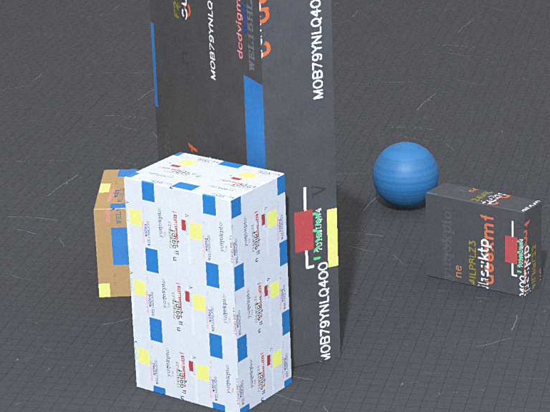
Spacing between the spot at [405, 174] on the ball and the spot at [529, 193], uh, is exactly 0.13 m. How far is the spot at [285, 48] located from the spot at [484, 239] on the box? Straight line: 0.29 m.
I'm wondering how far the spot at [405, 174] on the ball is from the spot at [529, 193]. You said it's 0.13 m.
